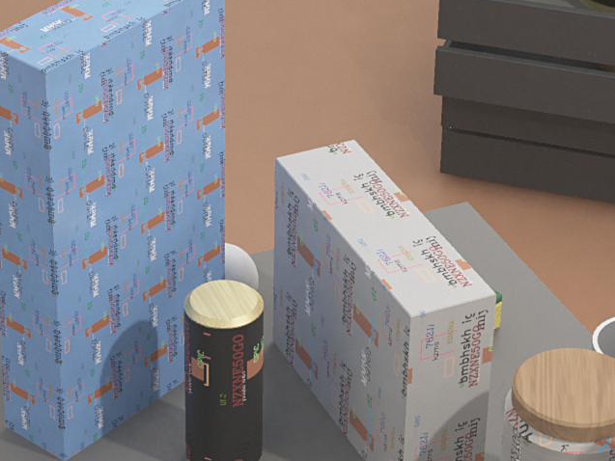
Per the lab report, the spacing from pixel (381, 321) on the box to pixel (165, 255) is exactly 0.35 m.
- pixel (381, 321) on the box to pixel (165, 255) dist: 0.35 m
